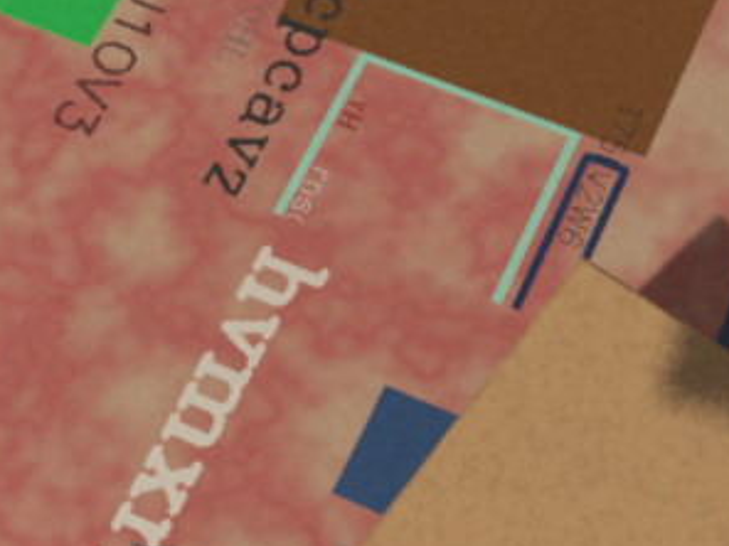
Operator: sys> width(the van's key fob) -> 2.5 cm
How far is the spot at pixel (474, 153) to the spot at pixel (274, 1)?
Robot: 5.4 cm
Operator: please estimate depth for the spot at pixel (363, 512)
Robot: 28.1 cm
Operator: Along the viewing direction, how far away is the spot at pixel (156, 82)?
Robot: 31.9 cm
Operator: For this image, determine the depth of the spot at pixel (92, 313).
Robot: 30.1 cm
